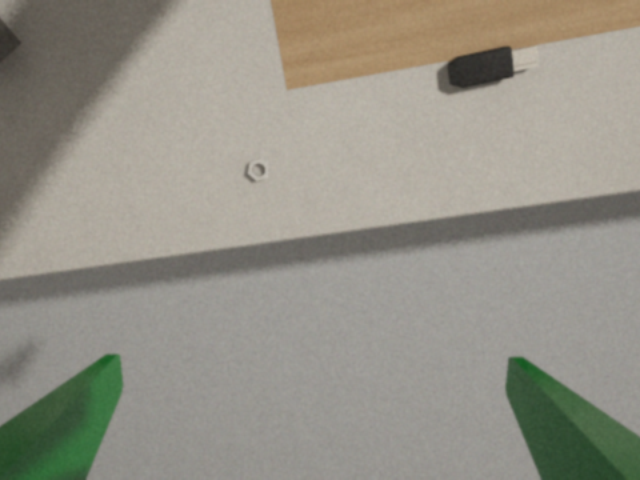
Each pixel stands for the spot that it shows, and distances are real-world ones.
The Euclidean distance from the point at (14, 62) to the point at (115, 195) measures 103mm.
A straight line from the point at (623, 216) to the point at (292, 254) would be 609mm long.
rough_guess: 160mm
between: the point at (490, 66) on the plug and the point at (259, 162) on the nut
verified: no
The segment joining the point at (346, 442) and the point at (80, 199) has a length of 1036mm.
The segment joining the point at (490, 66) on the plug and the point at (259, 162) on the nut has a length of 152mm.
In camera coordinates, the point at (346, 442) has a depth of 1320mm.
